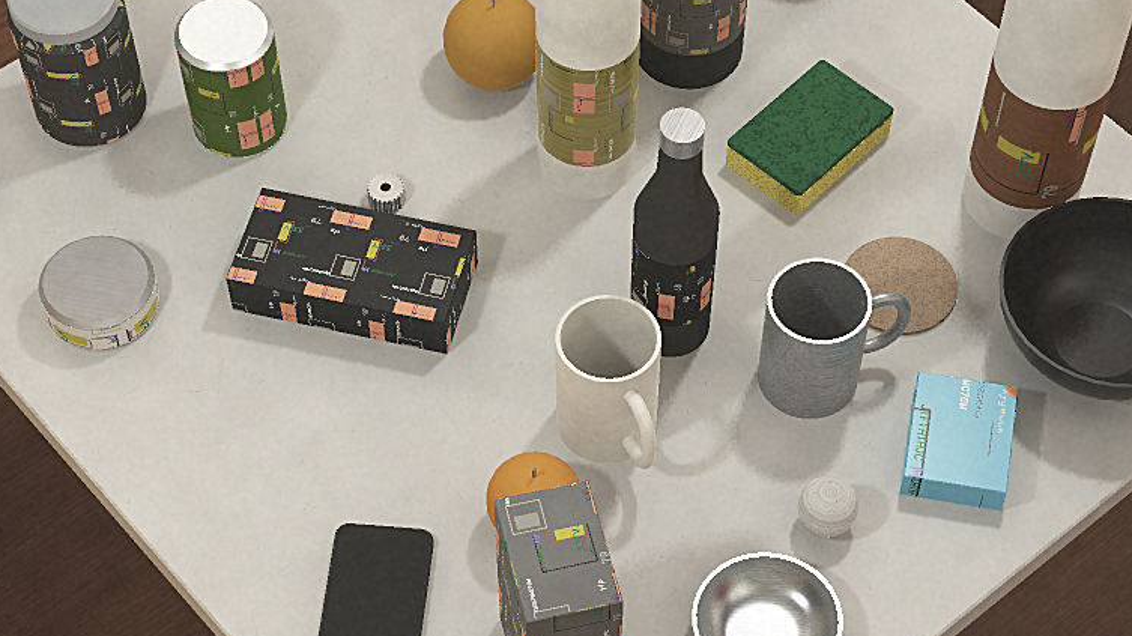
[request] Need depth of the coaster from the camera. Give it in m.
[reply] 1.76
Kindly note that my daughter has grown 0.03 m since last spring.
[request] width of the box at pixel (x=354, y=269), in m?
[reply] 0.1
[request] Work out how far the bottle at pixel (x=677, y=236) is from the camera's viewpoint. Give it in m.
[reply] 1.61
